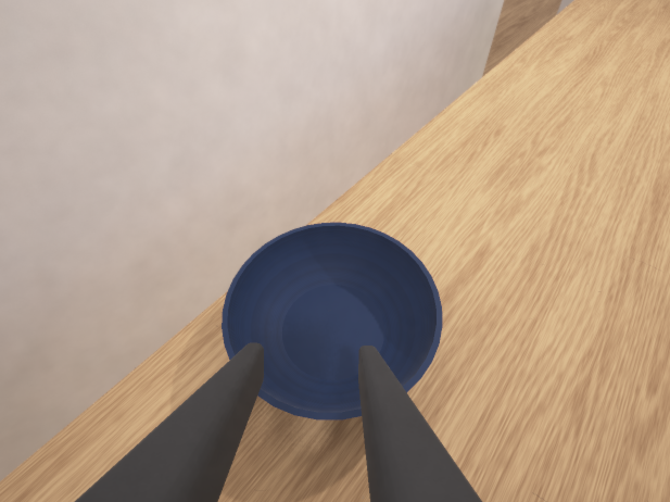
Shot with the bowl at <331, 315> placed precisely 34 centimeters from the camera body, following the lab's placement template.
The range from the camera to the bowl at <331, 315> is 34 centimeters.
